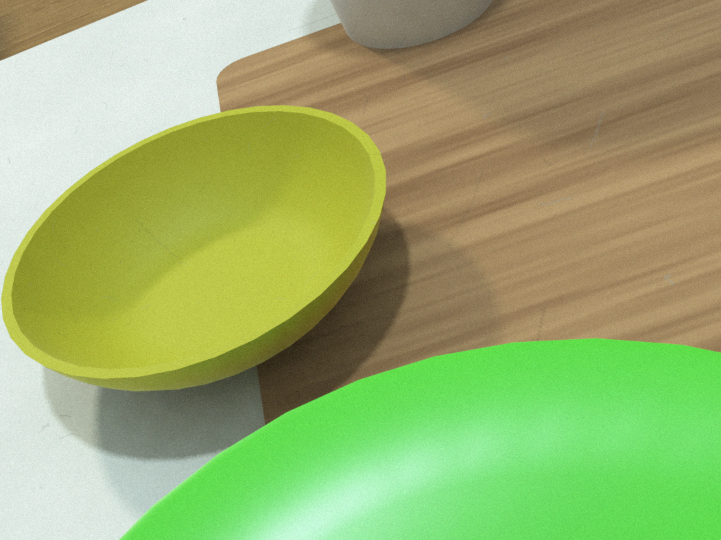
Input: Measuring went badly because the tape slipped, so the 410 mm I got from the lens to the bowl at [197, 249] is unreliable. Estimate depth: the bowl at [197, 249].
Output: ~318 mm
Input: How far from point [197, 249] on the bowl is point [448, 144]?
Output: ~84 mm
